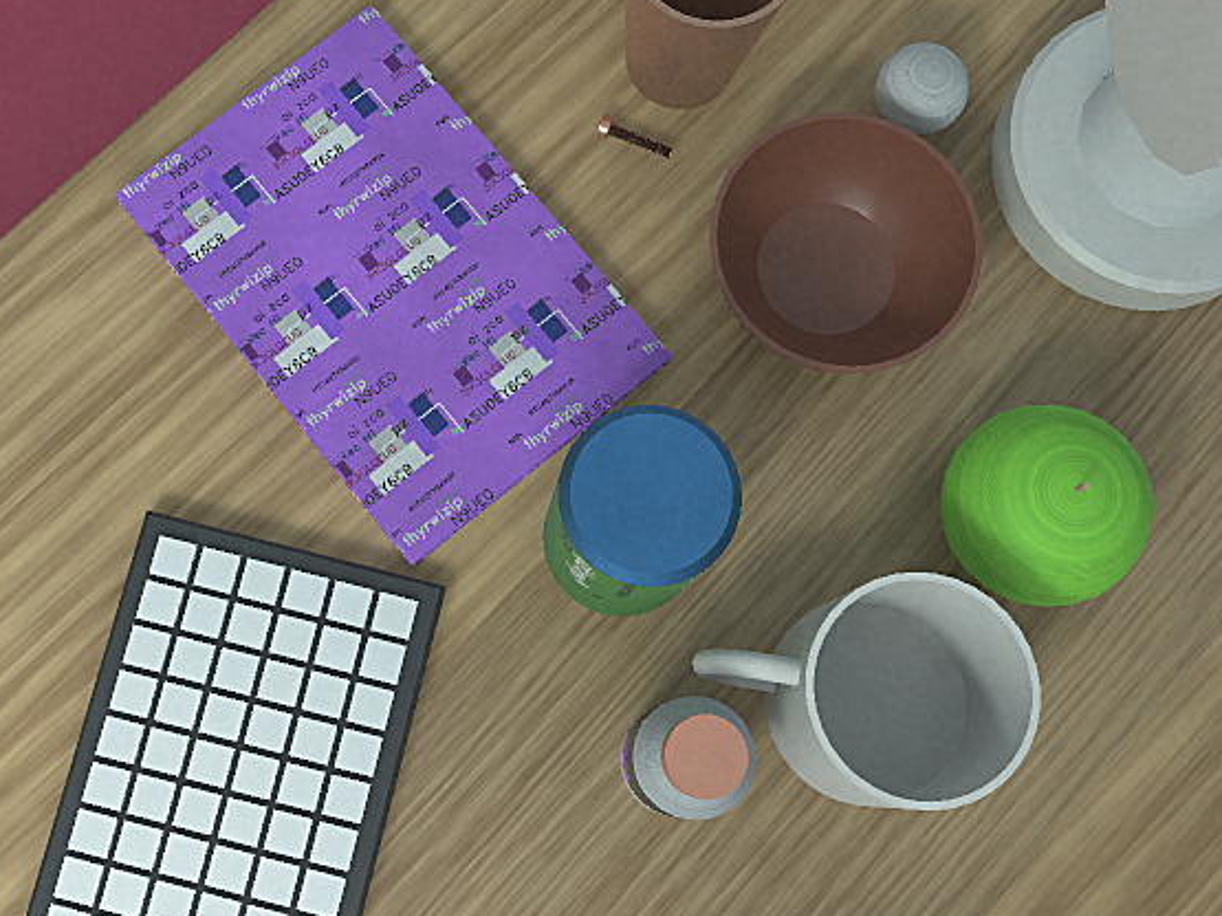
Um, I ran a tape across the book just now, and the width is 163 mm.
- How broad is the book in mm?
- 163 mm
